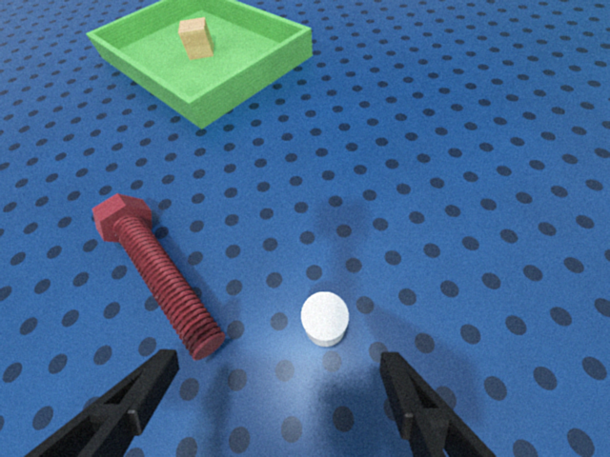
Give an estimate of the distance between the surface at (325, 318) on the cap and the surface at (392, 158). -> I'd say 5.9 inches.
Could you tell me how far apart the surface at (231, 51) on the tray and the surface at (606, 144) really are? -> About 15 inches.
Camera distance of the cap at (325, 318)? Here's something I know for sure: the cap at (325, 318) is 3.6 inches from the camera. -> 3.6 inches.
